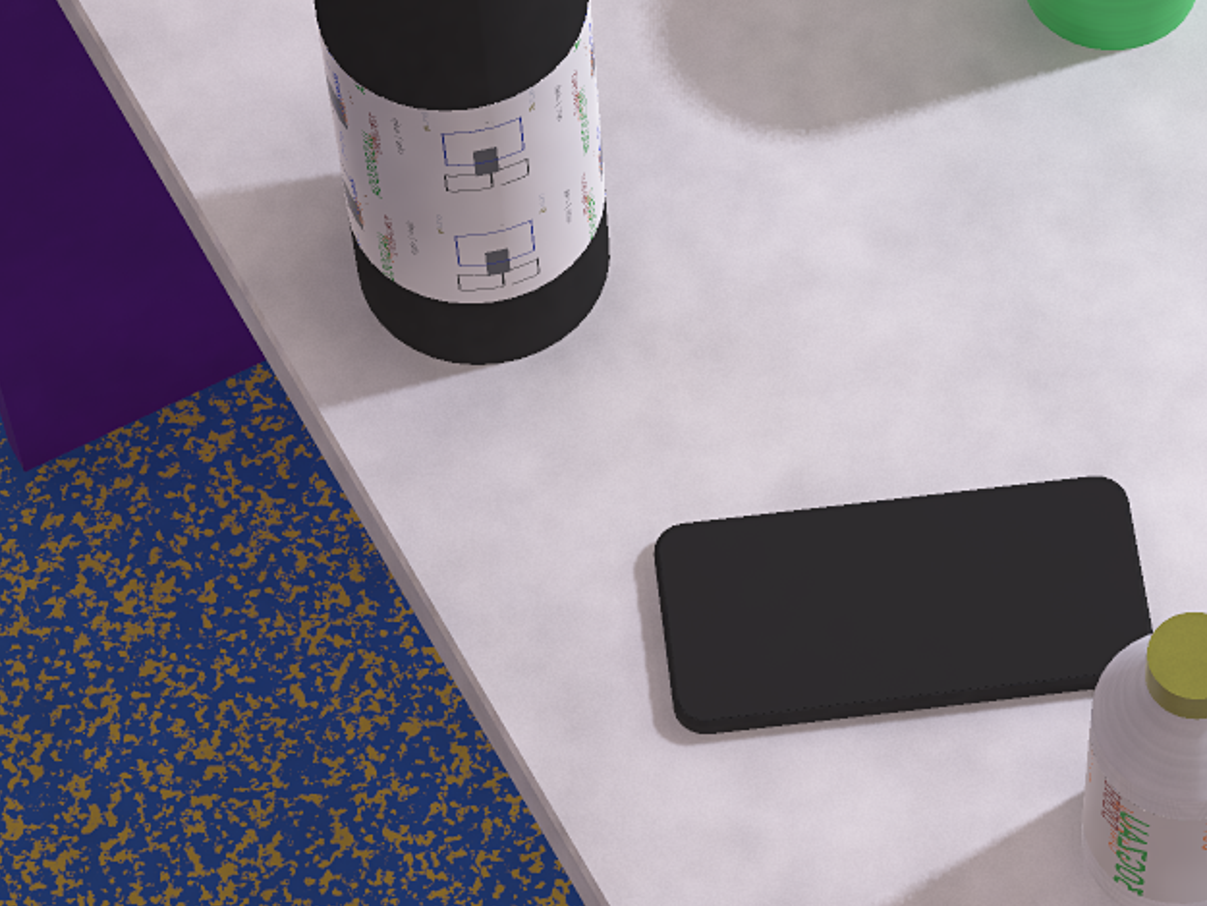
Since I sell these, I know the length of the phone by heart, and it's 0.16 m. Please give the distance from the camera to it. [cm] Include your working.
True span = 16.0 cm (from the question)
Edge pixels: (665, 632), (1142, 576)
Span in the image = sqrt((1142 - 665)**2 + (632 - 576)**2) = 480 px
Focal length ~ 5060 px
Depth = focal length * true span / span in the image = 5060 * 16.0 / 480 = 168.7 cm
